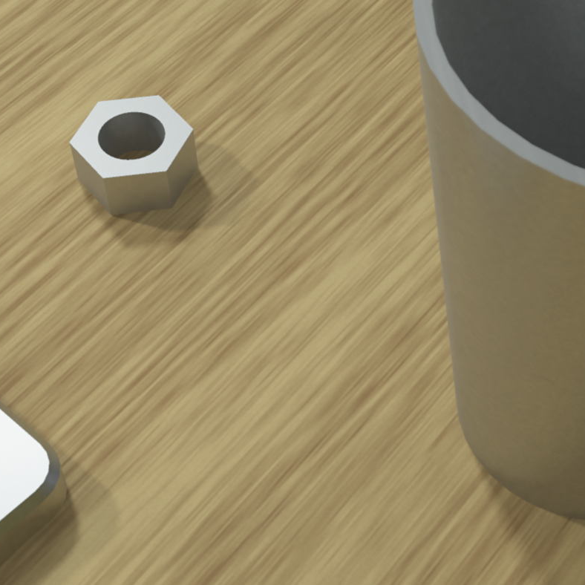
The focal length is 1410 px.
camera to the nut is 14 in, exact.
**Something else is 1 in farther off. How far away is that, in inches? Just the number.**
15

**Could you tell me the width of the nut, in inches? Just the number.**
1.2

